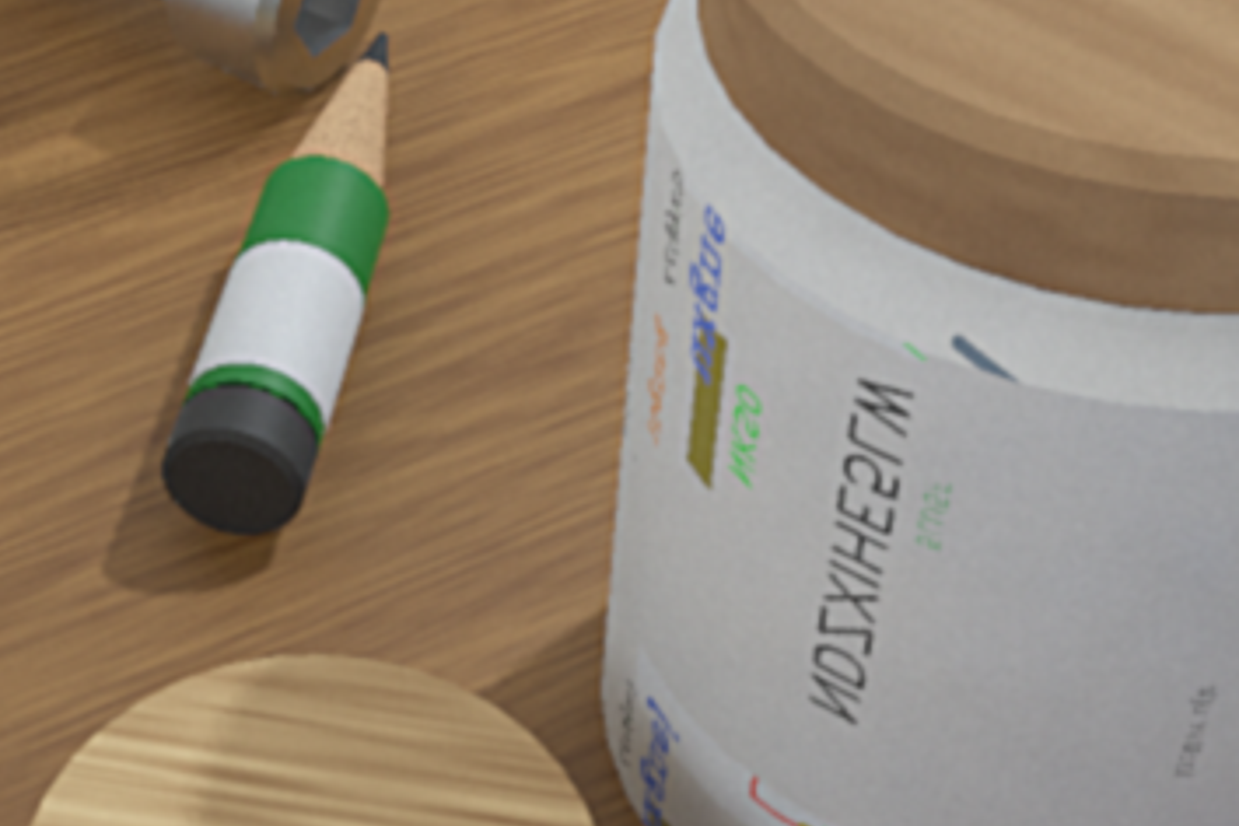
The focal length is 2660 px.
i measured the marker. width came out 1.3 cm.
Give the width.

1.3 cm

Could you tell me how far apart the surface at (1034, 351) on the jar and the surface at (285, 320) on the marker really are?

about 10.2 cm

